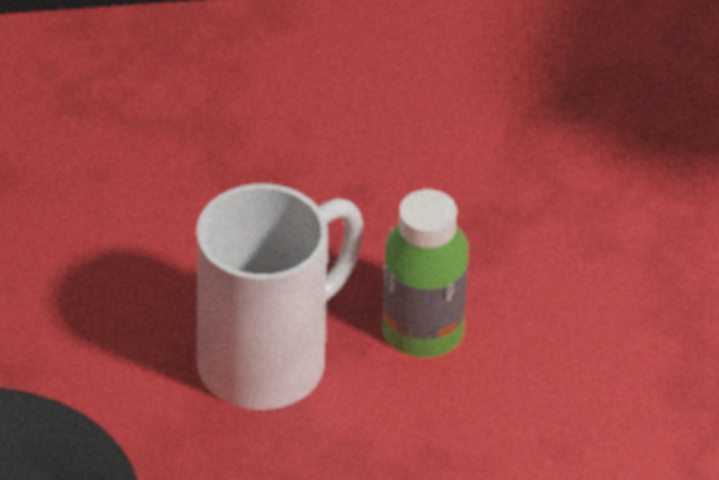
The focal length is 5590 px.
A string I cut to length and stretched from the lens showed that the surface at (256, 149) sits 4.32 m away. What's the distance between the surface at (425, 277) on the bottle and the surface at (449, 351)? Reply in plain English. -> It comes to 0.09 m.
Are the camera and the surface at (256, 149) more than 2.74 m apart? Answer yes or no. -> yes
